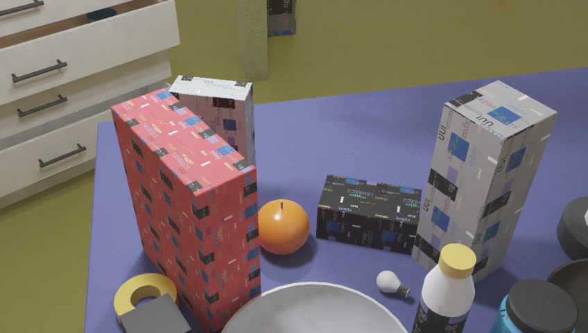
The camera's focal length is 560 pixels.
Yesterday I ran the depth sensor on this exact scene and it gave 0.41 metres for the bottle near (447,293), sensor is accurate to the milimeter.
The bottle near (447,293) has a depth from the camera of 0.41 metres.
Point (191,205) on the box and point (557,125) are 0.548 metres apart.
